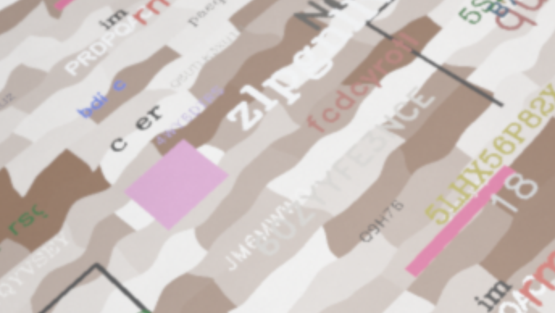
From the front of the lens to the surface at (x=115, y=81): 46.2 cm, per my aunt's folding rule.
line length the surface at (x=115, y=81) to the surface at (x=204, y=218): 10.5 cm
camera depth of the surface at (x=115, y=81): 46.2 cm
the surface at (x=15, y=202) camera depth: 42.8 cm
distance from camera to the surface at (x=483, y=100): 40.5 cm
